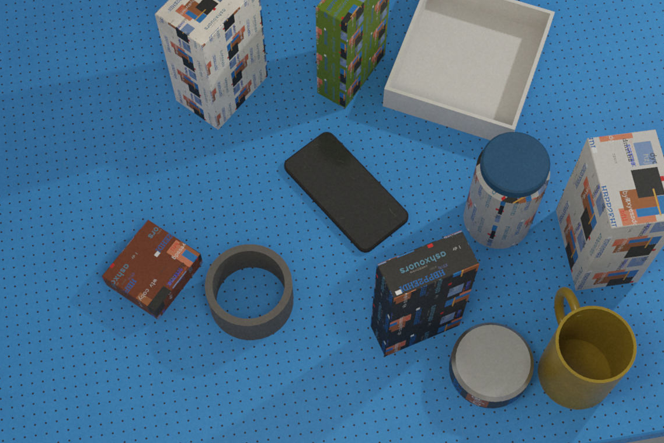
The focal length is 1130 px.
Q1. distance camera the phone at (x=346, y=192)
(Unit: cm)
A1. roughly 127 cm

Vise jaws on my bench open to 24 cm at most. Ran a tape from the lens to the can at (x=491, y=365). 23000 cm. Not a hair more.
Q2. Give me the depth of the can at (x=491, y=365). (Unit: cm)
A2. I think there's been a mix-up: it looks like 116 cm, not 23000 cm.

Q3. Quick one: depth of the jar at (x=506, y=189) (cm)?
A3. roughly 112 cm

